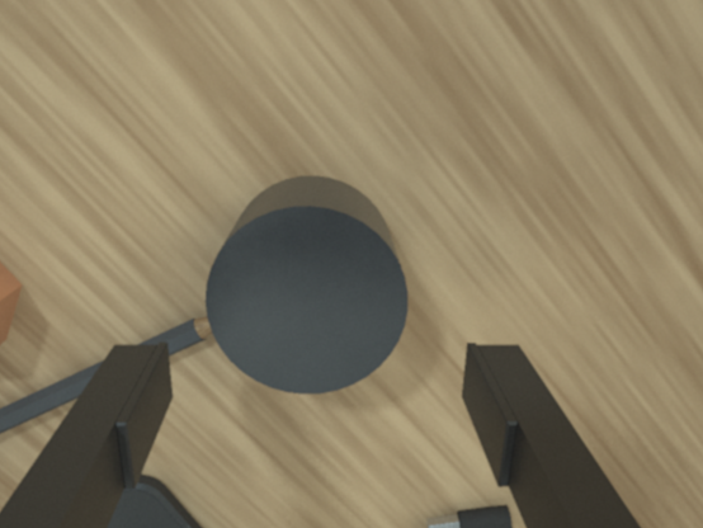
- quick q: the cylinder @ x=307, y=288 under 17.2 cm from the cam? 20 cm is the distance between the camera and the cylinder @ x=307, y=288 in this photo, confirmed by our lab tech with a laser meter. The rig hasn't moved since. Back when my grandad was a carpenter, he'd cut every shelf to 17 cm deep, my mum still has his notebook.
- no
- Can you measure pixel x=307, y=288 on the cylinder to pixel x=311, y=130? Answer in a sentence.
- In the real scene, pixel x=307, y=288 on the cylinder and pixel x=311, y=130 are separated by 7.1 cm, point to point.
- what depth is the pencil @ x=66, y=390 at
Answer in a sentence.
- The distance between the lens and the pencil @ x=66, y=390 is 25.8 cm.
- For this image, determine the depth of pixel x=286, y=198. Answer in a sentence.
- Seen from the camera, pixel x=286, y=198 lies at a depth of 20.5 cm.
